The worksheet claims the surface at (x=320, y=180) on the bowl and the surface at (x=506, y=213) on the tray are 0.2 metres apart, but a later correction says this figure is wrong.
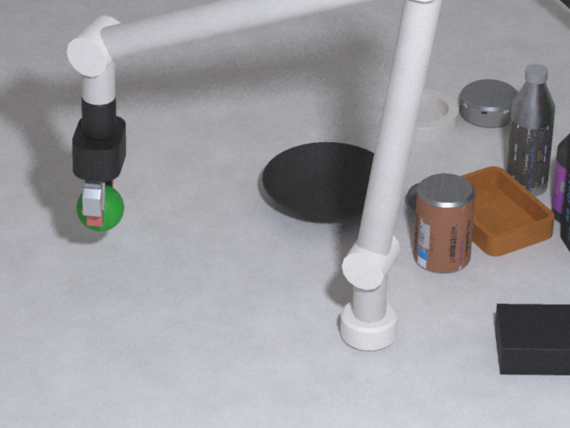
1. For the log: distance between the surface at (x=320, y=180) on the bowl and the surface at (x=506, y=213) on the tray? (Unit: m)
I get 0.26 metres.
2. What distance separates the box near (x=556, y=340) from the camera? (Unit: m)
Around 2.27 metres.
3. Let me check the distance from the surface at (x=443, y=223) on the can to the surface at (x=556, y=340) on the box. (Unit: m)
That's roughly 0.22 metres.
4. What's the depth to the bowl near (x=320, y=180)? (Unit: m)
Somewhere near 2.61 metres.
